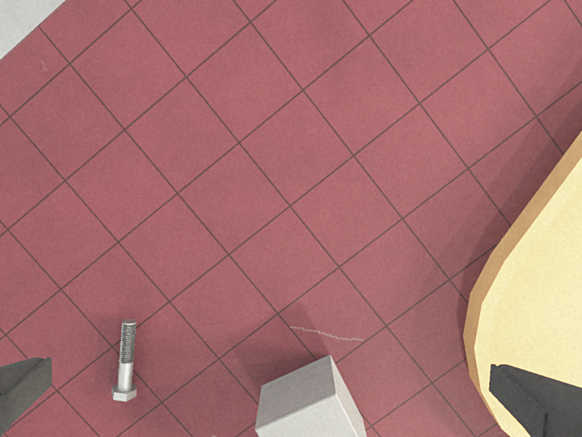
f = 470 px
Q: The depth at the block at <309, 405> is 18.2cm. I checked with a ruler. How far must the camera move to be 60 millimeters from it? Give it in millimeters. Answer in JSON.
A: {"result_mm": 122}
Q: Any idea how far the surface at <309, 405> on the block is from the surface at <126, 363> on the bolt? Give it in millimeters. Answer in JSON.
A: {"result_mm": 85}
